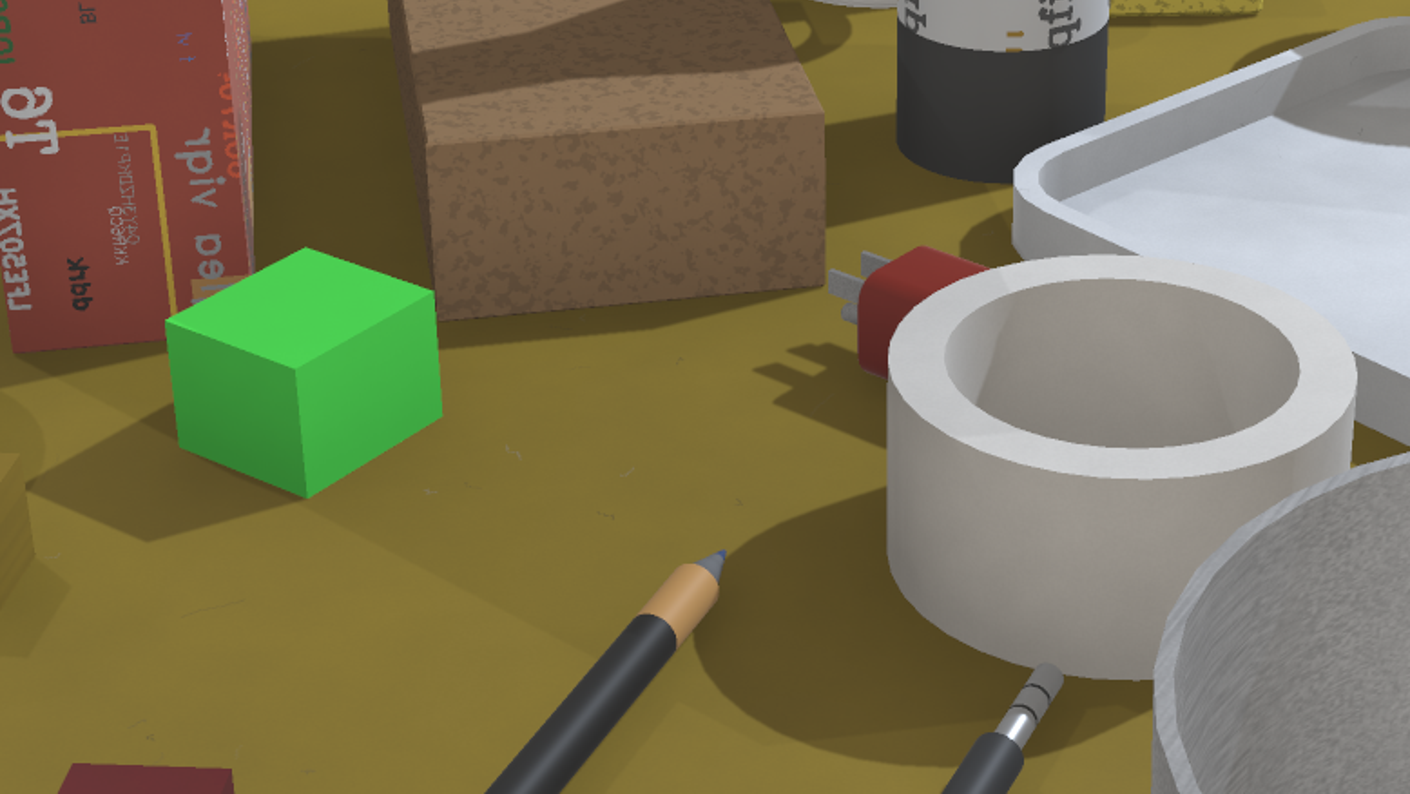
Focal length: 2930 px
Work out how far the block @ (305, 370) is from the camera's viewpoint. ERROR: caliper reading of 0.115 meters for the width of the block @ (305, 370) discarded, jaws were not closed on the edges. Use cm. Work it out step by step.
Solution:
Real size: about 6.7 cm
Endpoints: (178, 439), (434, 306)
Size in the image = sqrt((434 - 178)^2 + (439 - 306)^2) = 288 px
Distance = focal length * real size / size in the image = 2930 * 6.7 / 288 = 68.2 cm
